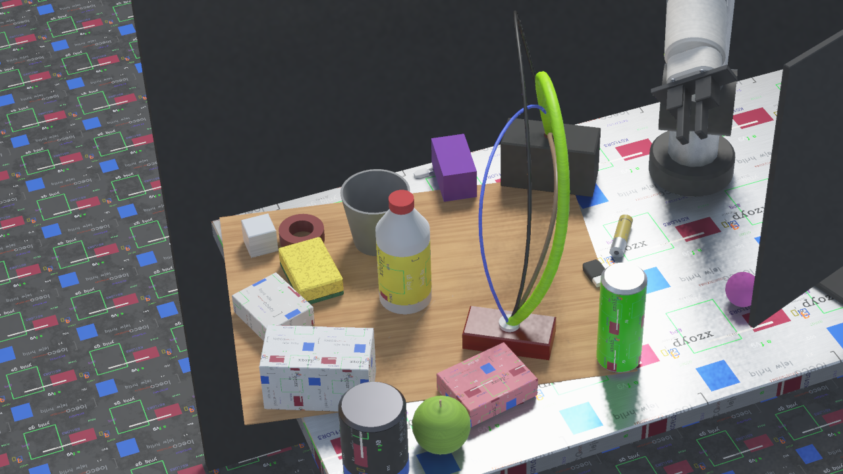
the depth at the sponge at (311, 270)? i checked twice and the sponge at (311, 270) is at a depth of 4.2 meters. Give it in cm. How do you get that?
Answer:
Distance from the camera ≈ 420.0 cm (as stated)
There's nothing to calculate: the depth is 420.0 cm.
